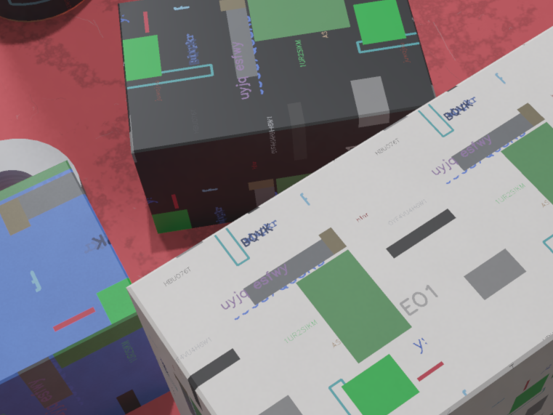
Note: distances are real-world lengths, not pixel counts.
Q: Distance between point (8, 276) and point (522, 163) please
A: 198 millimeters
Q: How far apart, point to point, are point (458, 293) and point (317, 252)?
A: 30 millimeters
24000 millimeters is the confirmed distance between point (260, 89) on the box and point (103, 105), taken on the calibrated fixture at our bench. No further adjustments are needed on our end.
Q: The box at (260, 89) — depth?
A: 394 millimeters
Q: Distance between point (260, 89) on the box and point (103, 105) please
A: I think there's been a mix-up: it looks like 111 millimeters, not 24000 millimeters.
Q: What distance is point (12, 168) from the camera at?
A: 437 millimeters
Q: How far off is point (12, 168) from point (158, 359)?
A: 226 millimeters
